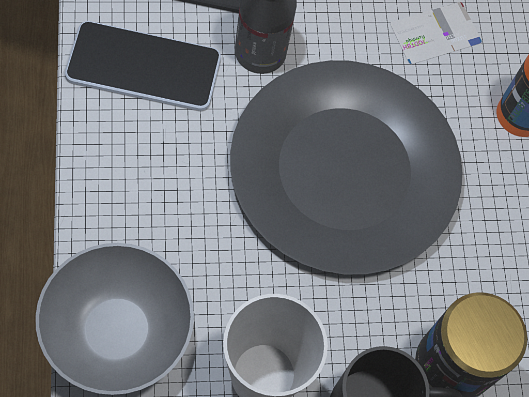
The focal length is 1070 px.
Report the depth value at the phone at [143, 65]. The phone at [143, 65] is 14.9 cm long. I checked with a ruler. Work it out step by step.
Actual size = 14.9 cm (as stated)
Opposite edges: (71, 50), (215, 81)
Size in pixels = sqrt((215 - 71)^2 + (81 - 50)^2) = 147 px
Depth = focal length * actual size / size in pixels = 1070 * 14.9 / 147 = 108.5 cm
